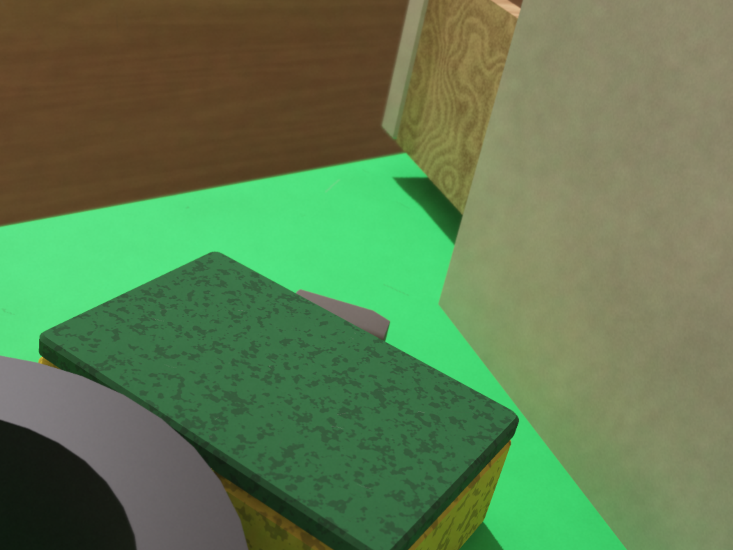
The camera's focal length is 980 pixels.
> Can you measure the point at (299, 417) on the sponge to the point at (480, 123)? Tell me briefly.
Roughly 172 mm in a straight line.
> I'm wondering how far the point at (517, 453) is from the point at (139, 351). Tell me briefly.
Around 113 mm.
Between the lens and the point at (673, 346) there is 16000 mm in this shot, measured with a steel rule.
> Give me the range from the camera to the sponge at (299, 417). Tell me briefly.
It's 216 mm away.
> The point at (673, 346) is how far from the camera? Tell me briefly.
About 234 mm, going by the photo. Is 16000 mm a typo?
